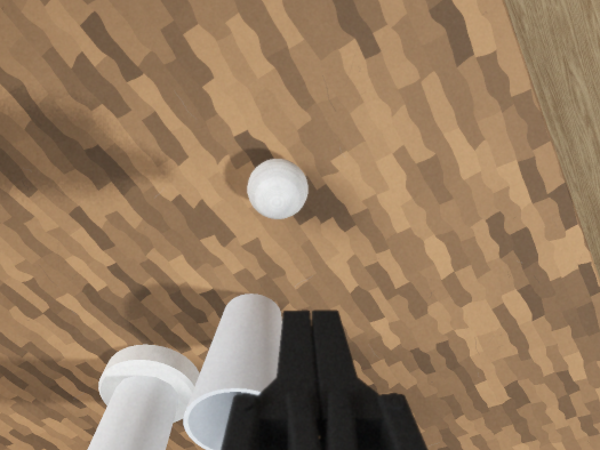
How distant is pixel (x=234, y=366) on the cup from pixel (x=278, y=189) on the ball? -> 116 millimetres
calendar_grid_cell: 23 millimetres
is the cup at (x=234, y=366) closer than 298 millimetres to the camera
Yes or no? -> Yes
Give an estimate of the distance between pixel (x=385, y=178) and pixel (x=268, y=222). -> 91 millimetres
